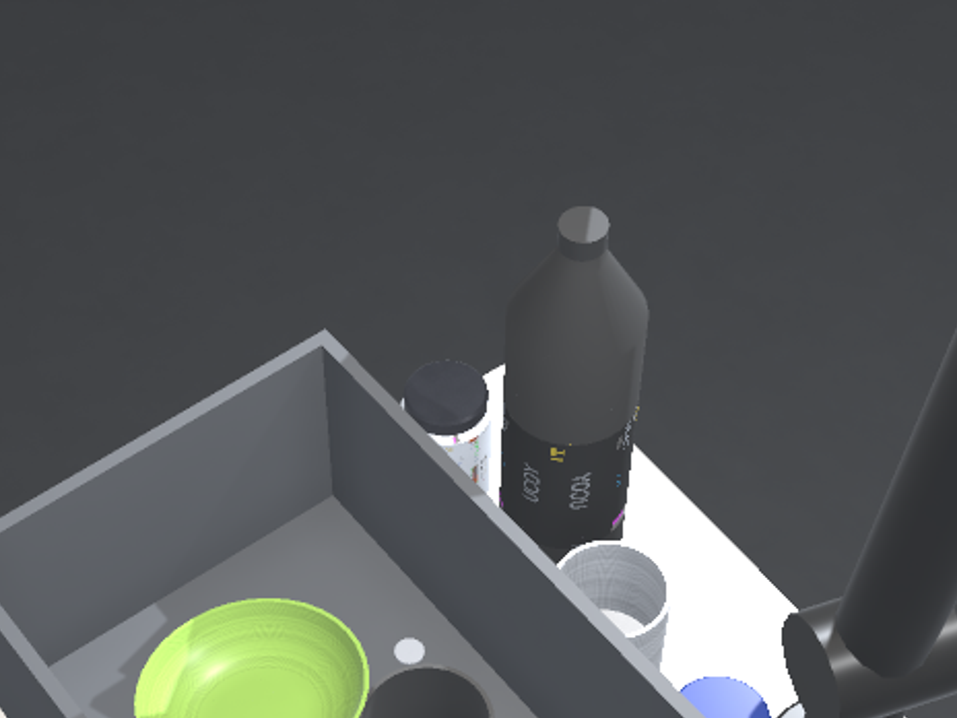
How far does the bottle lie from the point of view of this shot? 1.33 meters
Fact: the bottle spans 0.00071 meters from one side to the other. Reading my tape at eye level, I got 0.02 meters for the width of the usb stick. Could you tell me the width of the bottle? Roughly 0.08 meters. The 0.00071 meters figure must have the wrong number or unit.
